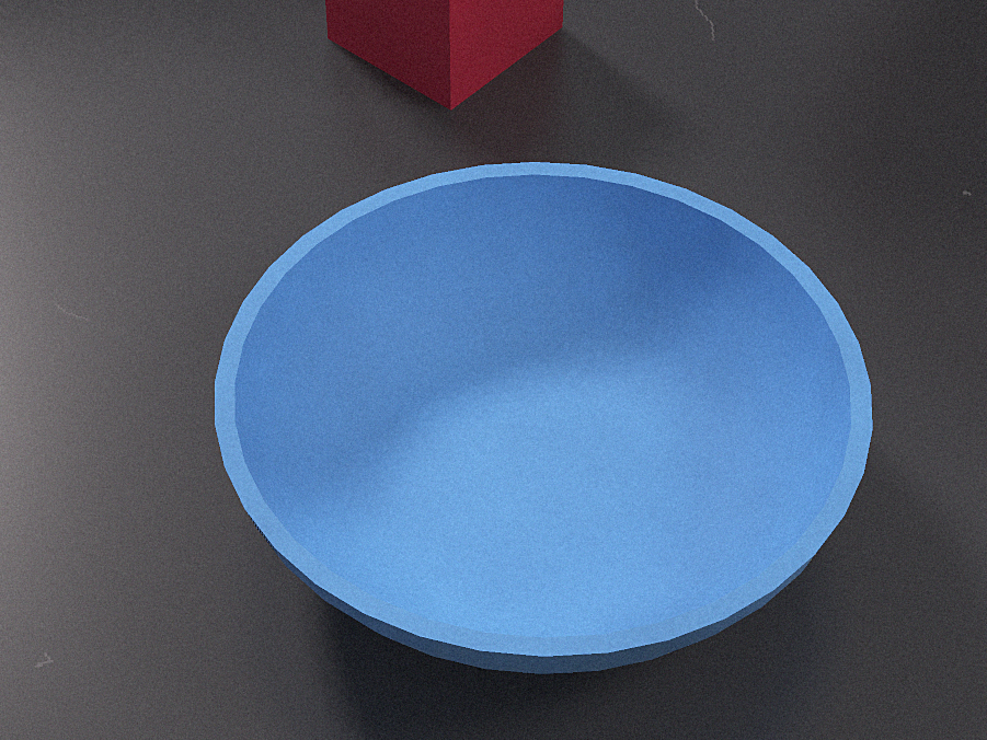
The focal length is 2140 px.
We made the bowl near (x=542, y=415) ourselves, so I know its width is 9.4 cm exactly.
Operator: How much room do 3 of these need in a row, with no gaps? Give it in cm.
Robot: 28.2
